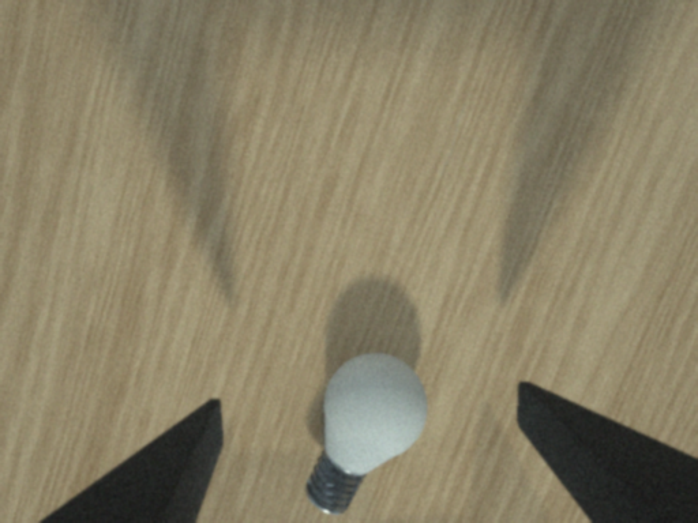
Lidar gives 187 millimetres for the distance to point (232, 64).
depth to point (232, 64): 187 millimetres
